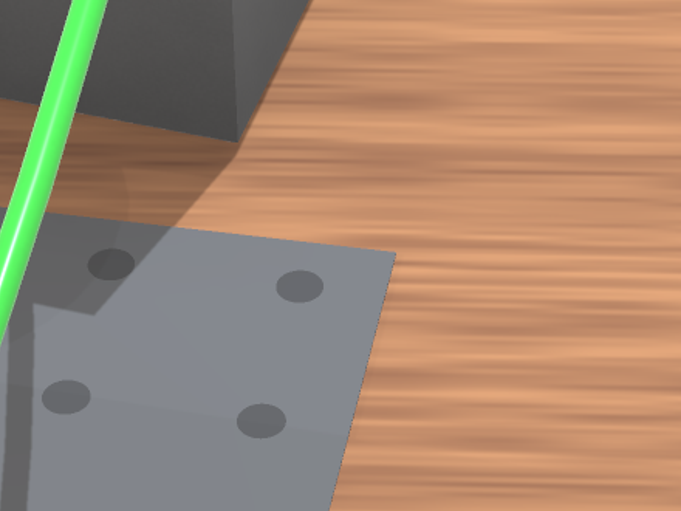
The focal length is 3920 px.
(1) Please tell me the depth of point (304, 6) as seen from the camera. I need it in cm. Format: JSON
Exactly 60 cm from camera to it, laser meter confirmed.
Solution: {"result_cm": 60}
